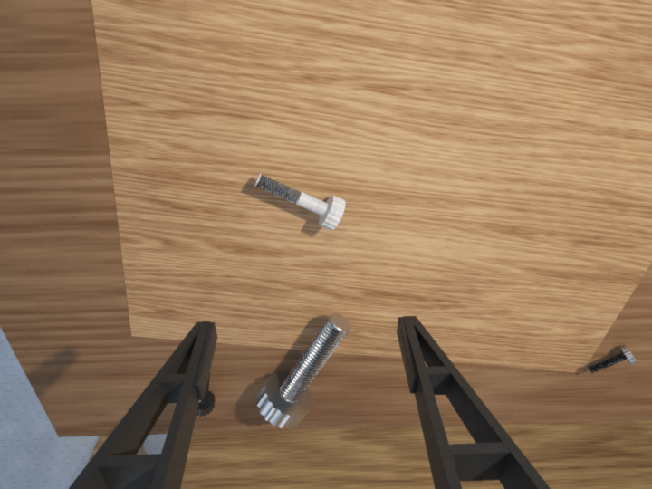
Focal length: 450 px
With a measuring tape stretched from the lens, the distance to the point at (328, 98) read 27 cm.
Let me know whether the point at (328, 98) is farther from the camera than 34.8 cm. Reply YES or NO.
NO.
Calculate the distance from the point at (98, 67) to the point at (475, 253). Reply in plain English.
Taking depth into account, the point at (98, 67) and the point at (475, 253) are 27.5 cm apart.
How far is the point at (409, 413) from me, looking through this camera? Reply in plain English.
Relative to the camera, the point at (409, 413) sits at a depth of 43.1 cm.
